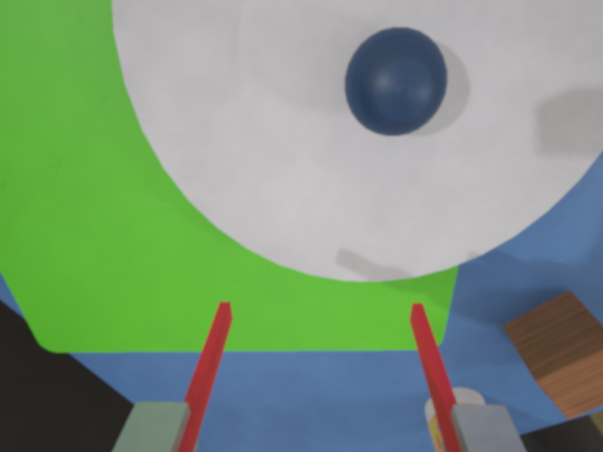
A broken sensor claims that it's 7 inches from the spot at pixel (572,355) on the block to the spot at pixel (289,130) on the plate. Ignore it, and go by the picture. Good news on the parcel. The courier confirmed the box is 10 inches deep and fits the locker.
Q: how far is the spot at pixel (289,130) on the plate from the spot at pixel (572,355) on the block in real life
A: Close to 9 inches.
